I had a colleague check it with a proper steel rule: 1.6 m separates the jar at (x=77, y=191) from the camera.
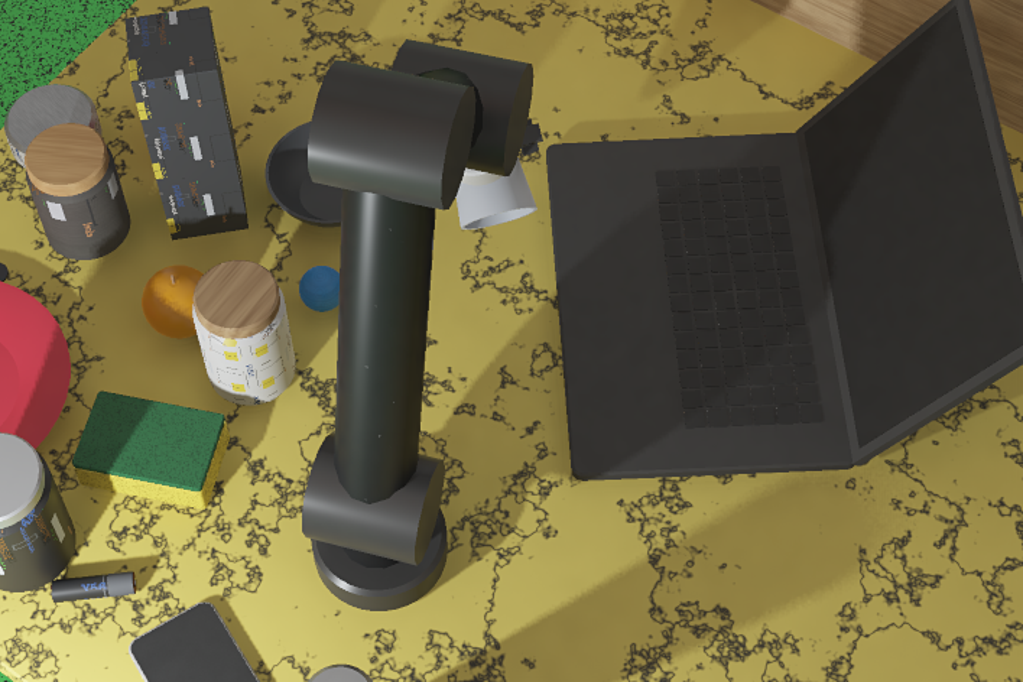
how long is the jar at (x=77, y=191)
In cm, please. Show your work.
Distance from the camera = 160.0 cm (given)
Opposite edges: (57, 126), (96, 258)
Size in the image = √((96 − 57)² + (258 − 126)²) = 138 px
Focal length ≈ 1880 px
True size = distance from the camera × size in the image ÷ focal length = 160.0 × 138 ÷ 1880 = 11.7 cm
